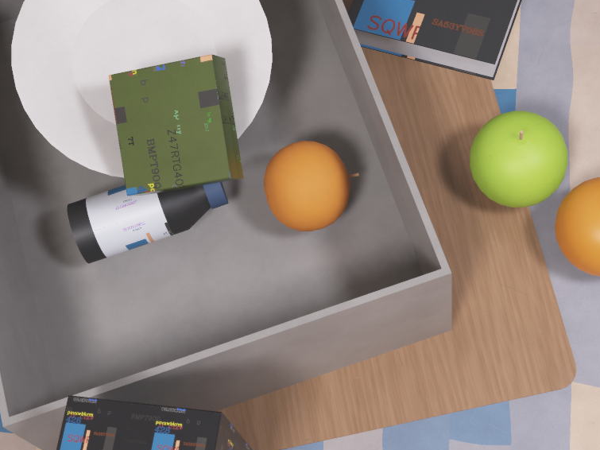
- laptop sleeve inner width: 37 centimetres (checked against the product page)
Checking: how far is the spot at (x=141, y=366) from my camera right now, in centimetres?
82.2 centimetres

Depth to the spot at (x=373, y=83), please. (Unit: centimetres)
75.7 centimetres

